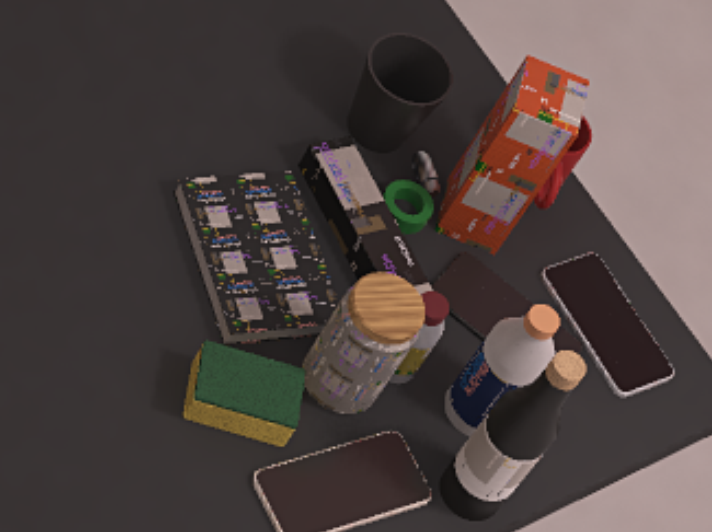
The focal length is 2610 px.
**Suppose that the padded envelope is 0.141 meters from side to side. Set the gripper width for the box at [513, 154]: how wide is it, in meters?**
0.08

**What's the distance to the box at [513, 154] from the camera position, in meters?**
2.45

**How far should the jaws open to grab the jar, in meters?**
0.07

